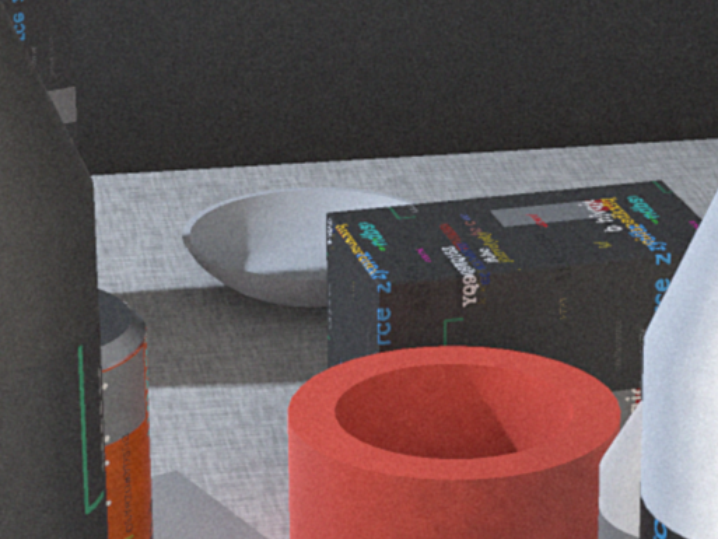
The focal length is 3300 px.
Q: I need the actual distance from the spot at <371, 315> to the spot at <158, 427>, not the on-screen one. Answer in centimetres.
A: approx 9.9cm
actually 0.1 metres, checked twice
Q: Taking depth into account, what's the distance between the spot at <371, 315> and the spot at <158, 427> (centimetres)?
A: It's 10cm, as stated.
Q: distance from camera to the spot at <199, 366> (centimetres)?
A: The camera is 123cm from the spot at <199, 366>.
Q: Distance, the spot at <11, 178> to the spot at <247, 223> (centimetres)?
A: It comes to 51.3cm.
